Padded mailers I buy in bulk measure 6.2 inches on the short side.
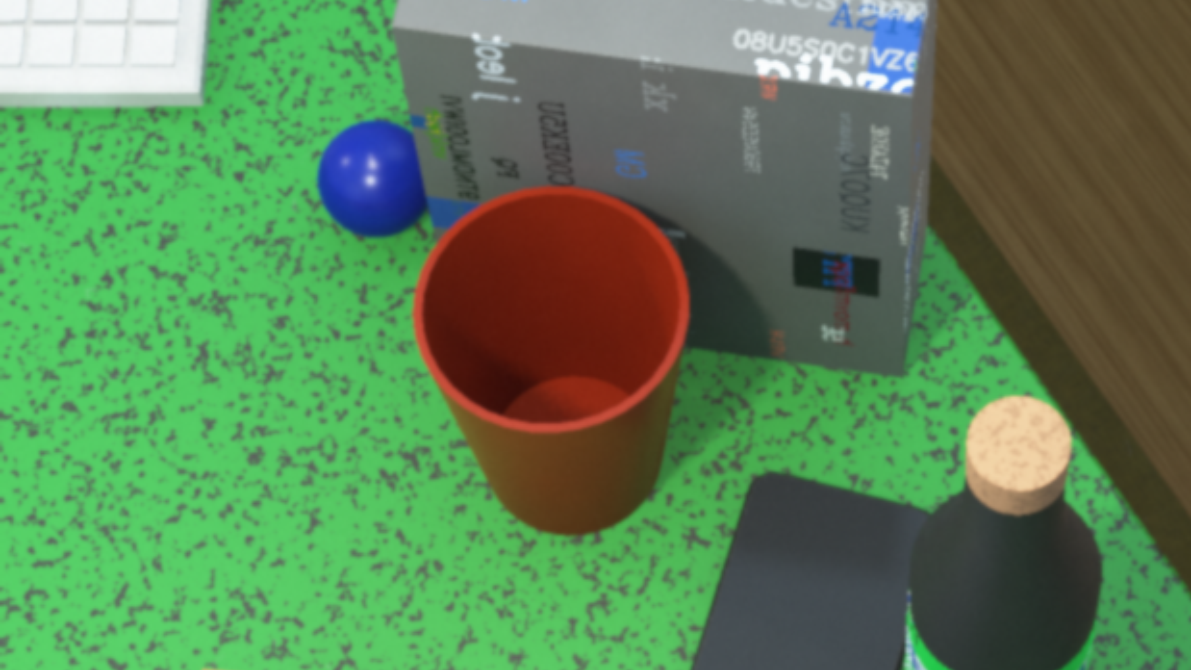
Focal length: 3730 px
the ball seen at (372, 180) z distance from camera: 52.5 inches
